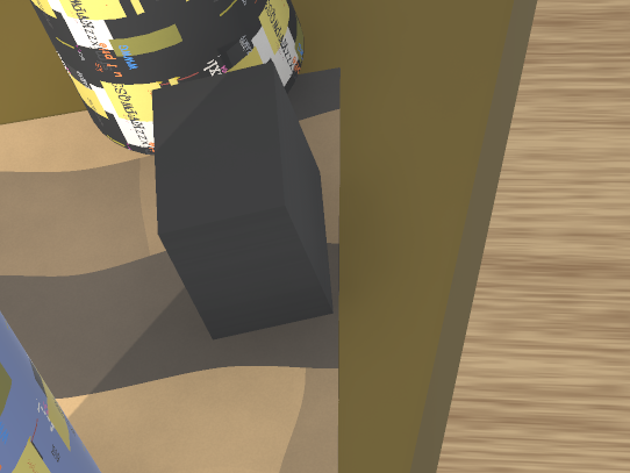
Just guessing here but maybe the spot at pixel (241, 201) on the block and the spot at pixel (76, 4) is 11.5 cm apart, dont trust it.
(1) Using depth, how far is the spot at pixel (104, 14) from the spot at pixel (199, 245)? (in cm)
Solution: Around 8.9 cm.
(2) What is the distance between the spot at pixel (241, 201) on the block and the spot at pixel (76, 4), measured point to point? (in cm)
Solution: Around 9.4 cm.
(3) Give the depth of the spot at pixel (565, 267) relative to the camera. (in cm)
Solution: Around 175.9 cm.
